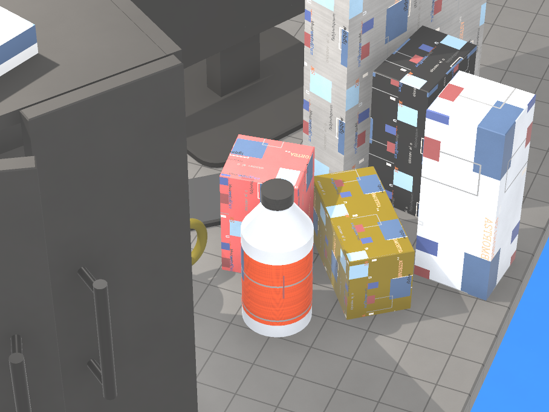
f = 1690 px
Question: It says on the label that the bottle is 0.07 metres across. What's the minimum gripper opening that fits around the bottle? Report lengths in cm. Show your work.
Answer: Real size = 7.0 cm (as stated)
No estimate is needed, so the answer is 7.0 cm.
